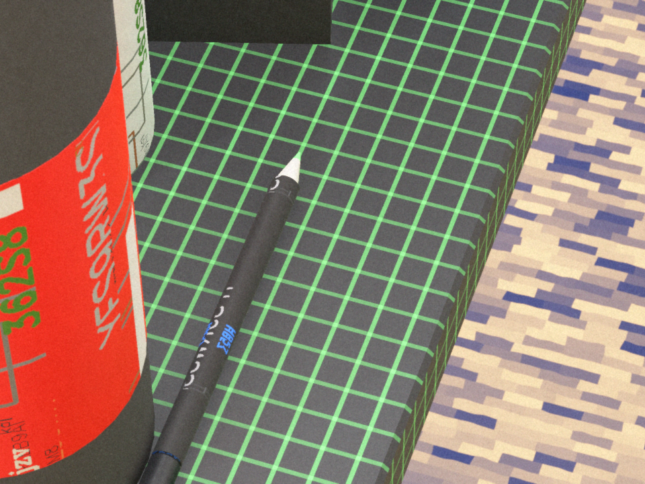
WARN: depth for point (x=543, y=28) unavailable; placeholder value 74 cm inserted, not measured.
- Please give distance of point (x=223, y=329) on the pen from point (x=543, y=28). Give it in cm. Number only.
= 16.5
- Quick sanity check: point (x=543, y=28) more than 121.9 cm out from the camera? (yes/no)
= no
